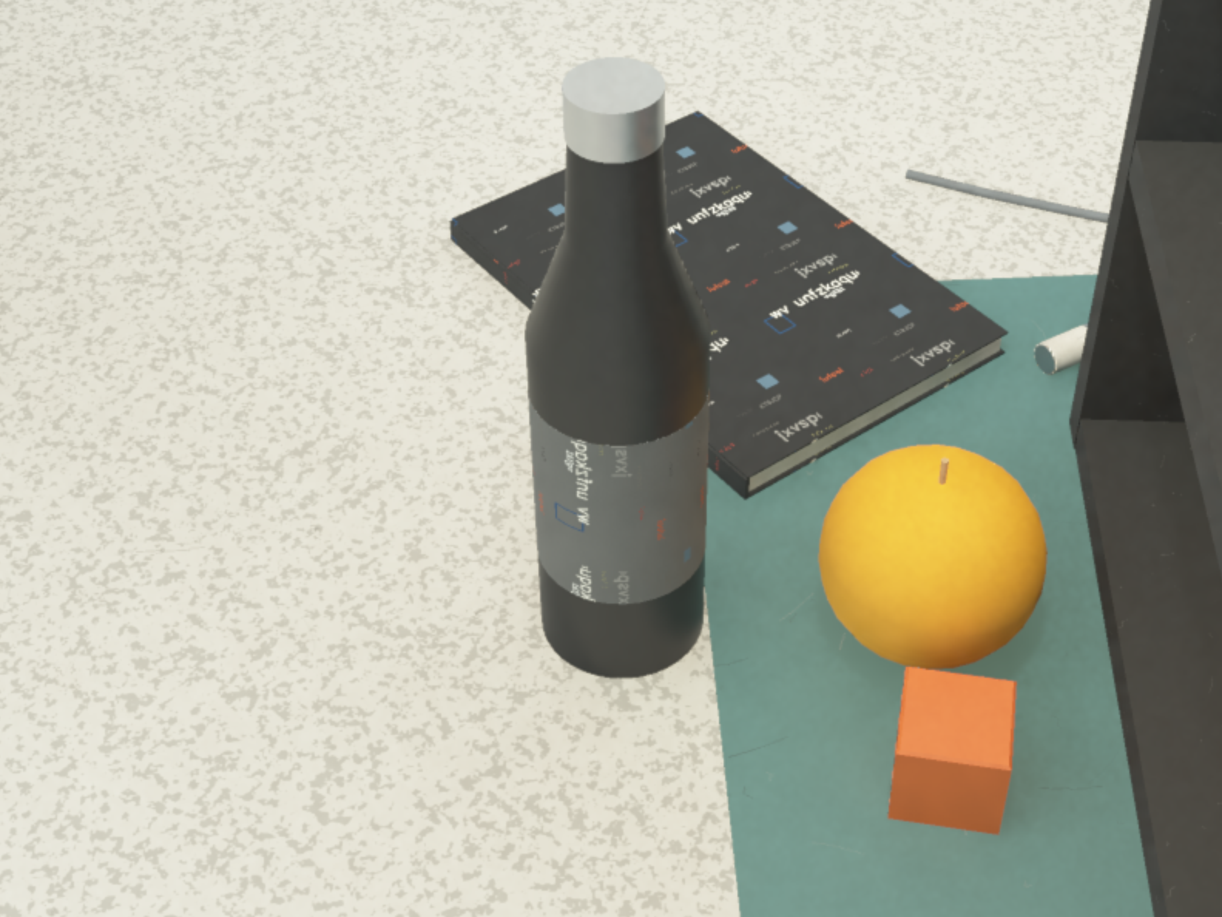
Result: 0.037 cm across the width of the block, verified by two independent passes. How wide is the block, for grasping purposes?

0.037 cm can't be right. It looks like about 0.037 m.

